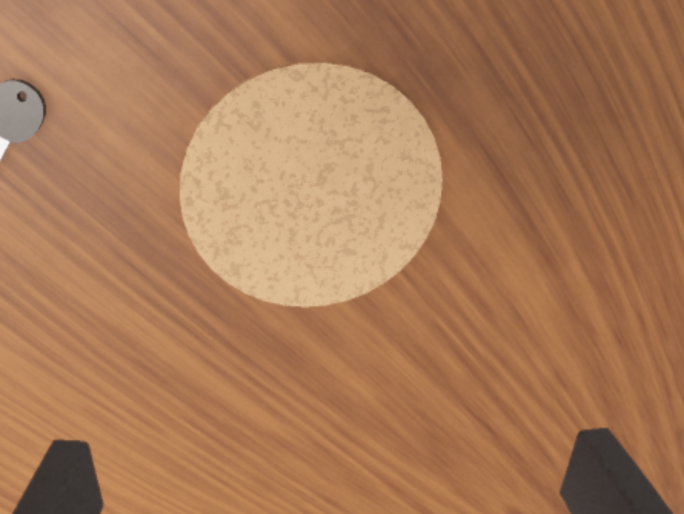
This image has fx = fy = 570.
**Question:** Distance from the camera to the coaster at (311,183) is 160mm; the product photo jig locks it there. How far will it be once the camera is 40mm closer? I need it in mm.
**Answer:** 120

